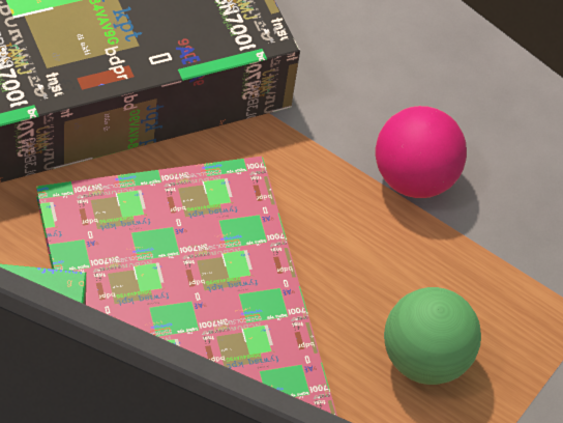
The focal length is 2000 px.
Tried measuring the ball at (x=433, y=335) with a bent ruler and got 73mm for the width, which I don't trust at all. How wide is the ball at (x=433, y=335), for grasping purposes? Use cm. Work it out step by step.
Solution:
Depth ≈ 115.2 cm
Endpoints: (384, 335), (480, 335)
Apparent span = 480 - 384 = 96 px
True span = depth * apparent span / focal length = 115.2 * 96 / 2000 = 5.5 cm
